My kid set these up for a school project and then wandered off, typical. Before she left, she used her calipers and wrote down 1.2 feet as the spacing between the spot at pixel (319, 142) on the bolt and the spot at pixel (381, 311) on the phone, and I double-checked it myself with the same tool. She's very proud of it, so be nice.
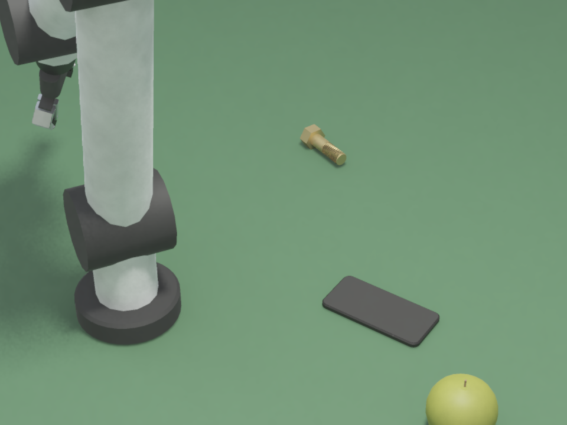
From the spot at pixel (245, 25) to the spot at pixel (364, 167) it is 1.5 feet.
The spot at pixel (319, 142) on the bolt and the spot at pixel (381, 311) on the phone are 1.2 feet apart.
